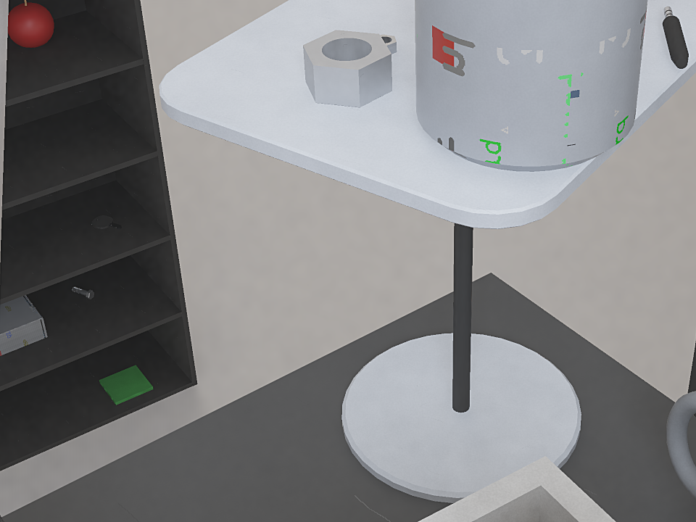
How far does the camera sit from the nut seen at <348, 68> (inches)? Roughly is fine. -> 20 inches
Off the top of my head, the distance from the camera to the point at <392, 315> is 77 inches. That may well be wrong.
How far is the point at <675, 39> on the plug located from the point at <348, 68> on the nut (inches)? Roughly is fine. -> 6 inches
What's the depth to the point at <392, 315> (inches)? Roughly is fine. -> 82 inches
